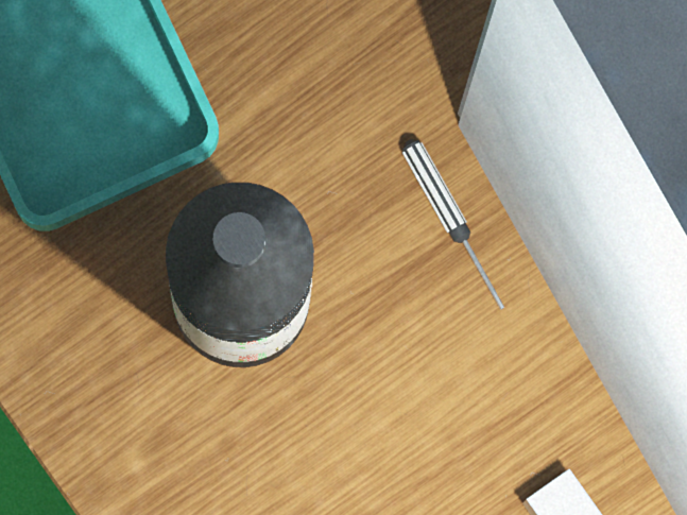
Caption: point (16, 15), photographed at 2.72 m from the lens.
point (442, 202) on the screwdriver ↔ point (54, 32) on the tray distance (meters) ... 0.28
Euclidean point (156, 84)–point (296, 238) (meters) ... 0.29
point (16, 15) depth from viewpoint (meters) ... 2.72
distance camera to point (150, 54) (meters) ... 2.72
